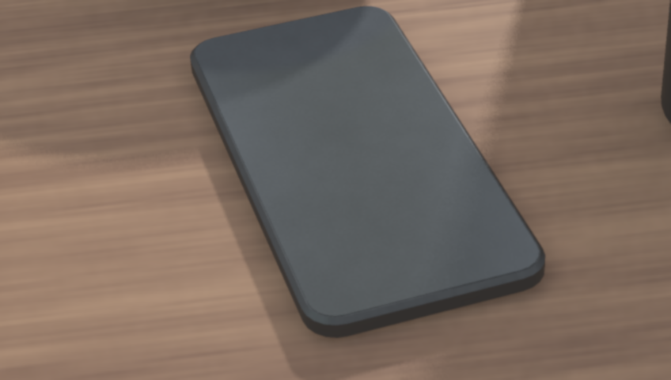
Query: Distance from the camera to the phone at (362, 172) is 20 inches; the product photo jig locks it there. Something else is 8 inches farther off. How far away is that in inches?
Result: 28
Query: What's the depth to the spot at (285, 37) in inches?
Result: 22.4
